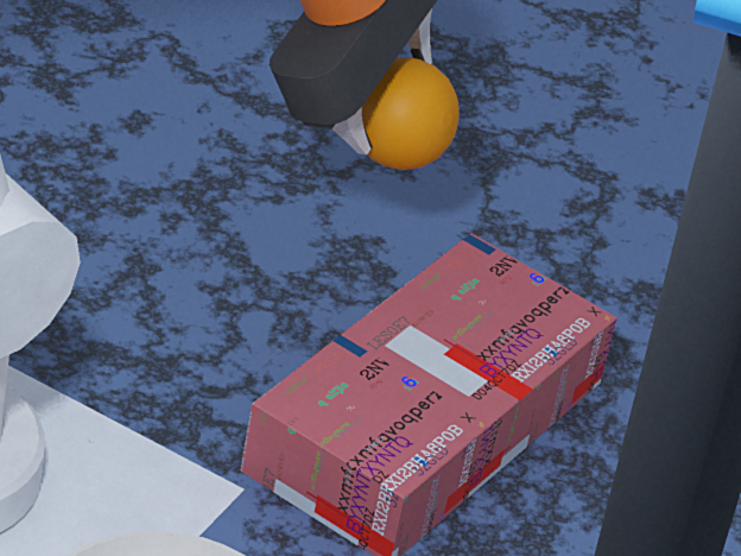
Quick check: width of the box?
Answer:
0.12 metres
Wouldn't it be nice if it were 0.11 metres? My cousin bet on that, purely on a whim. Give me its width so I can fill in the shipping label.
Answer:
0.12 metres
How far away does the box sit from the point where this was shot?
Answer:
1.97 metres
